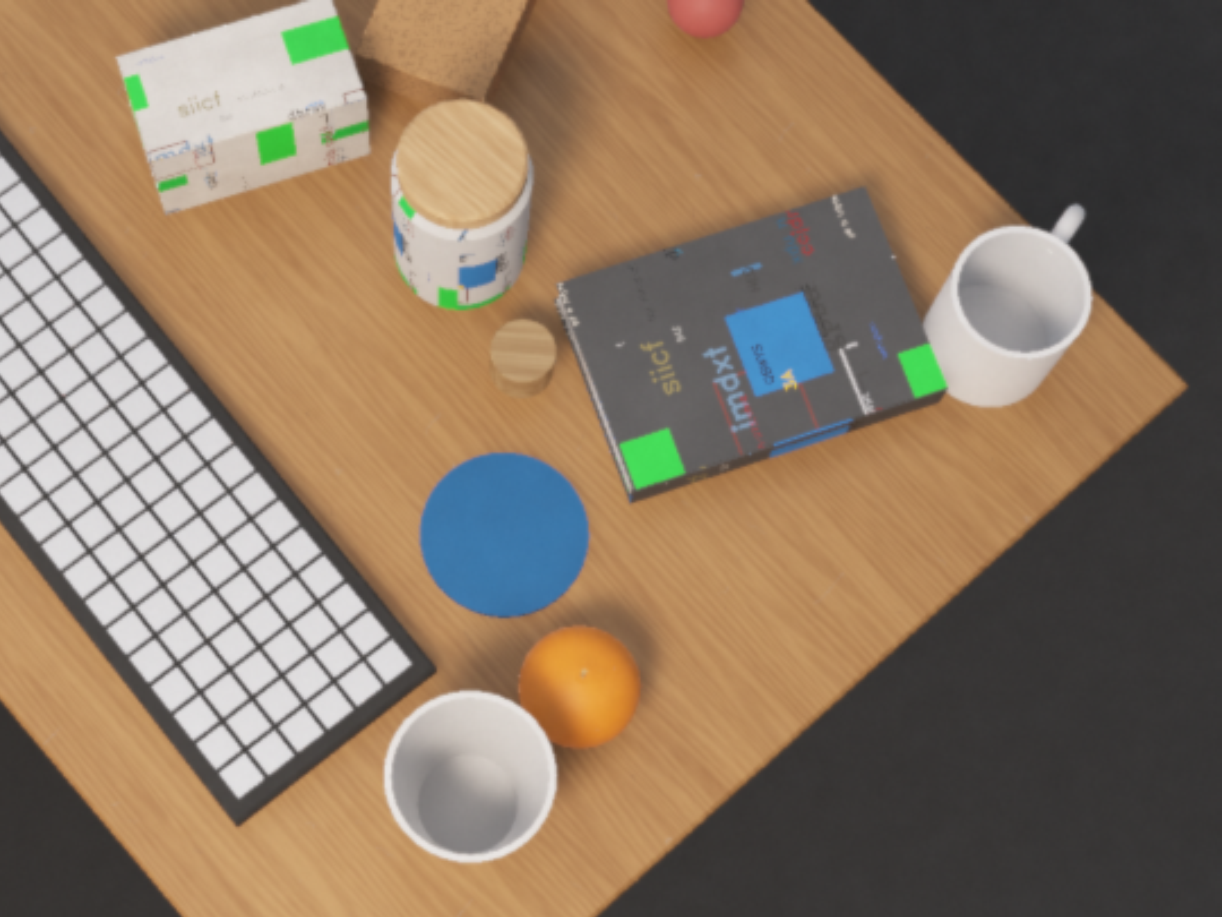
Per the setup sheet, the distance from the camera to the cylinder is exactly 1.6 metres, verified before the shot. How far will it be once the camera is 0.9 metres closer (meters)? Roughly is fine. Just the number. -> 0.7
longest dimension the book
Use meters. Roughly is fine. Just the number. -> 0.23
